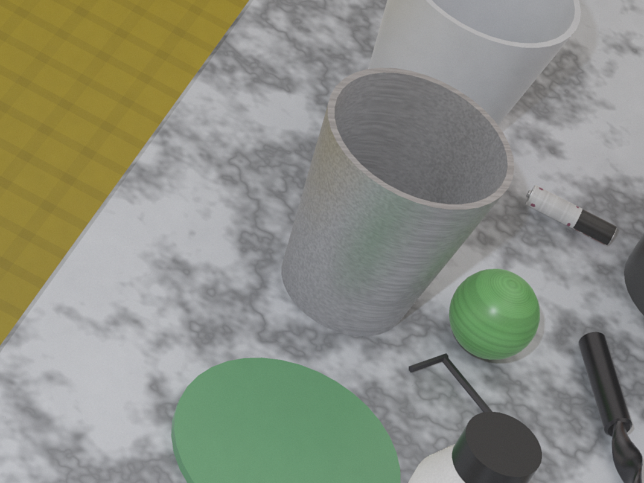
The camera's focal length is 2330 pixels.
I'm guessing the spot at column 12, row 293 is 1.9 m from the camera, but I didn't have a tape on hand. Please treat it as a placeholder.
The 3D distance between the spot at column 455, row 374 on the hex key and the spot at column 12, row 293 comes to 1.168 m.
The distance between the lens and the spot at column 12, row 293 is 2.128 m.
